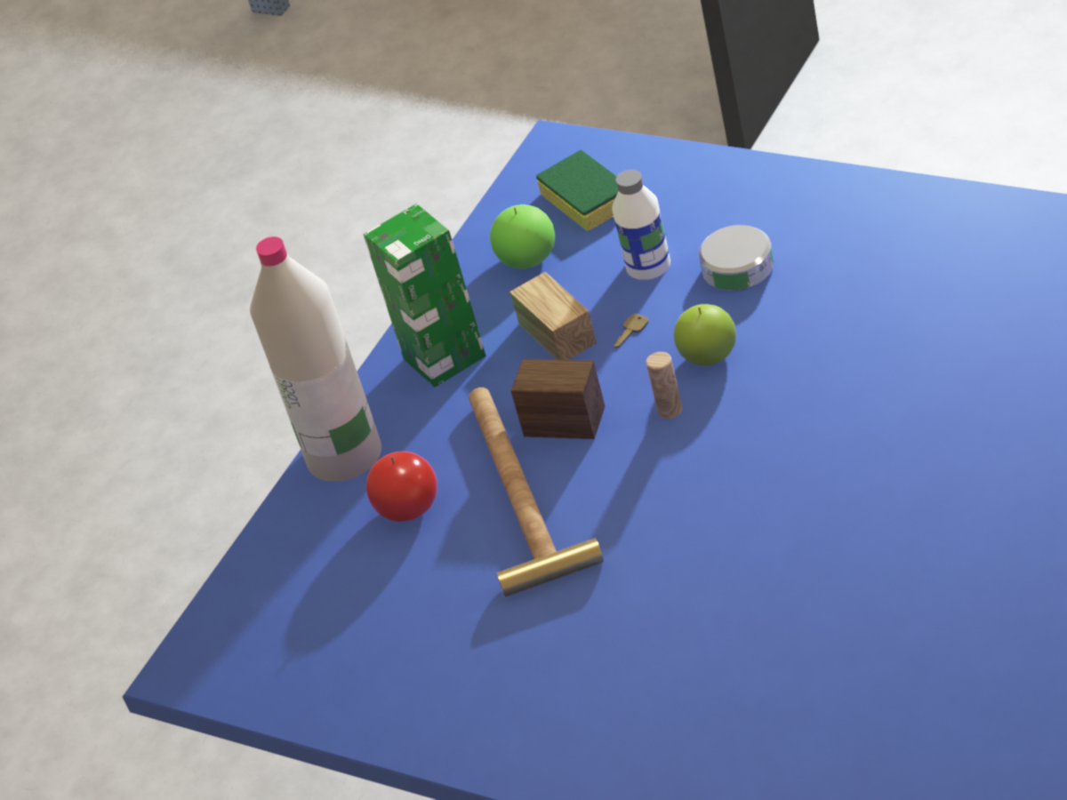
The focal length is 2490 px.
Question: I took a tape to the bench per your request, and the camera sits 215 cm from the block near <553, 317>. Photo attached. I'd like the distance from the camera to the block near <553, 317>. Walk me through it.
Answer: Distance from the camera = 215.0 cm (from the question)
So the depth is 215.0 cm.
